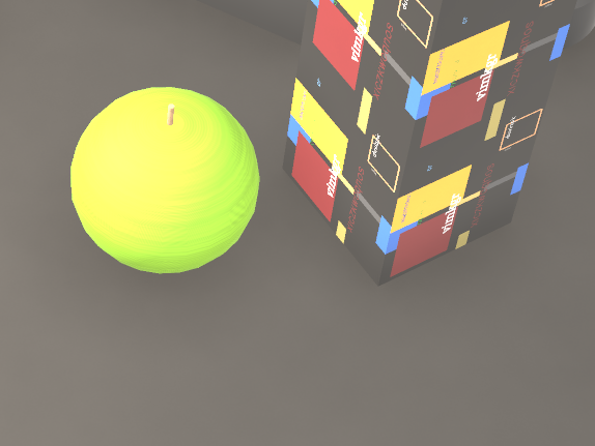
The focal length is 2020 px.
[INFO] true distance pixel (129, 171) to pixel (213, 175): 33 mm.
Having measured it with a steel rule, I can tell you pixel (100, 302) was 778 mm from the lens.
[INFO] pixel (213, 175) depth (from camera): 747 mm.
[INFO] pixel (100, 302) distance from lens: 778 mm.
